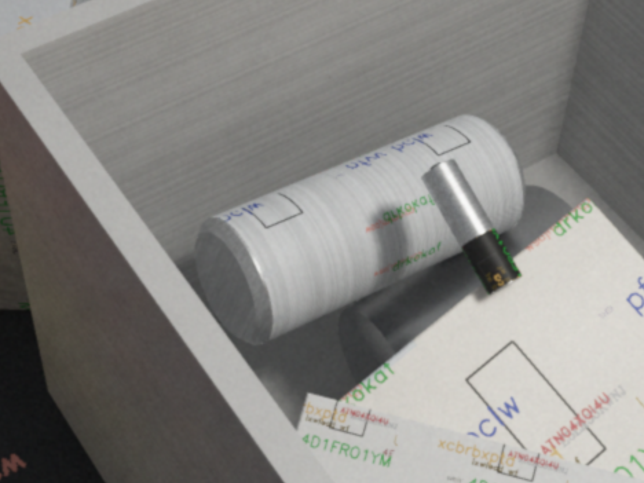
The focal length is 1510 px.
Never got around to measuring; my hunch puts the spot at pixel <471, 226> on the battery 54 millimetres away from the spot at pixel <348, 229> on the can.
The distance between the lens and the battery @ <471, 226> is 543 millimetres.
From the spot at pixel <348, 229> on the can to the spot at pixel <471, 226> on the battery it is 58 millimetres.
